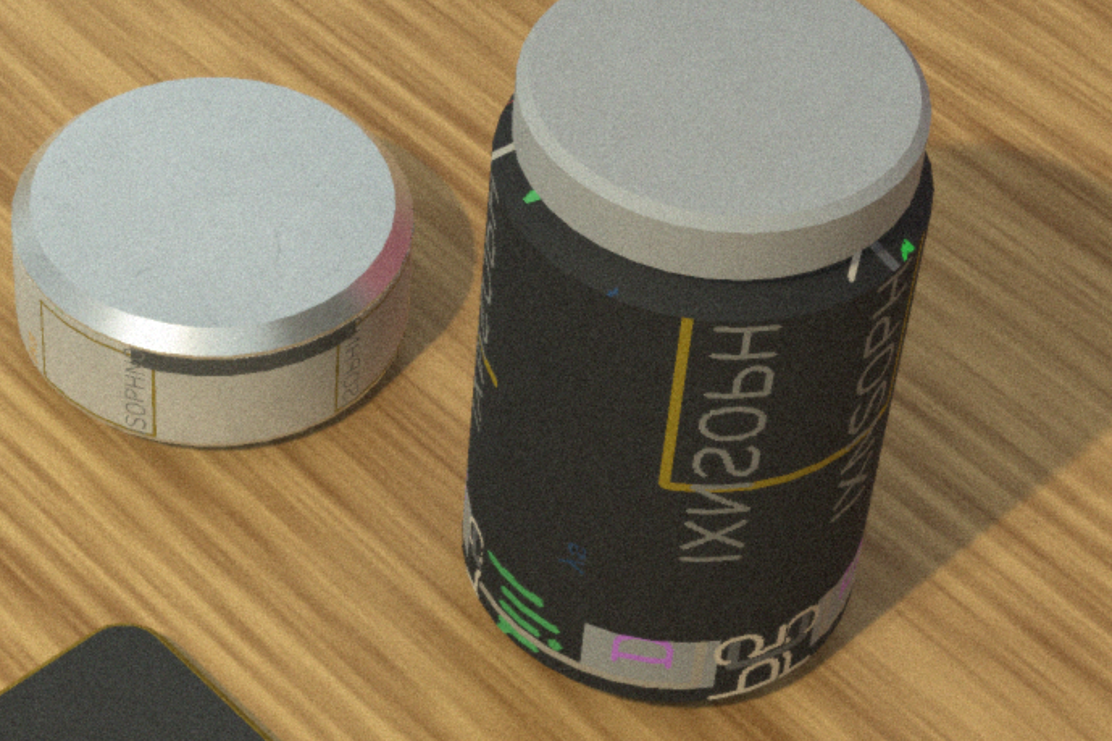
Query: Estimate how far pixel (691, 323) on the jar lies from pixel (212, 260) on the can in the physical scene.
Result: 143 mm
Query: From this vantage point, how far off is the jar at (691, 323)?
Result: 540 mm
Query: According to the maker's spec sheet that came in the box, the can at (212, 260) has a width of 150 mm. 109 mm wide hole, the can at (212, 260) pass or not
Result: No
